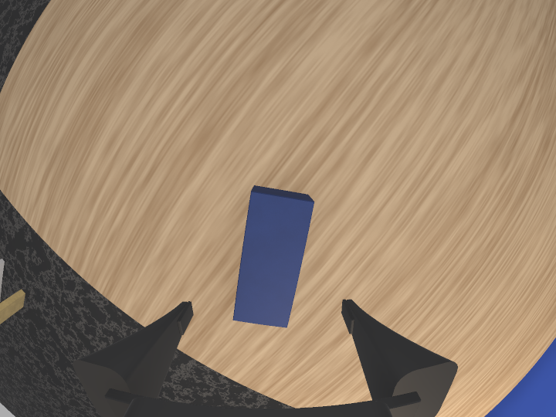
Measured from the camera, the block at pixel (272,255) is 216 mm away.
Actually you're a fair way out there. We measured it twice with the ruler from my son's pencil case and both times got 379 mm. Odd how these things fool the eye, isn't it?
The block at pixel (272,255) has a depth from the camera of 379 mm.
